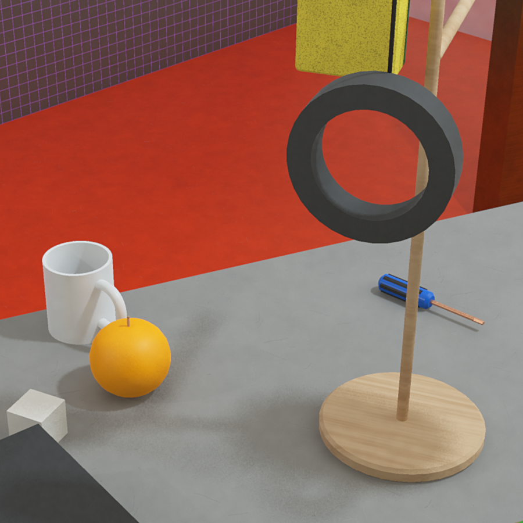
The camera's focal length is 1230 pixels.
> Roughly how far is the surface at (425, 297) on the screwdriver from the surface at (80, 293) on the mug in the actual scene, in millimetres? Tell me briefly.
About 346 millimeters, straight-line.
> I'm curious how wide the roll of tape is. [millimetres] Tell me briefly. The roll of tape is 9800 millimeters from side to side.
About 107 millimeters, going by the photo. Is 9800 millimeters a typo?
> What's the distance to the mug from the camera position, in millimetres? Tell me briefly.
The mug sits about 1169 millimeters away.
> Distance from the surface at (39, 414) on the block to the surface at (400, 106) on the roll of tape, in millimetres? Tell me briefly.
Somewhere around 455 millimeters.
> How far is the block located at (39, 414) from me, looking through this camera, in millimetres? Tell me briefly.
Maybe 1044 millimeters.
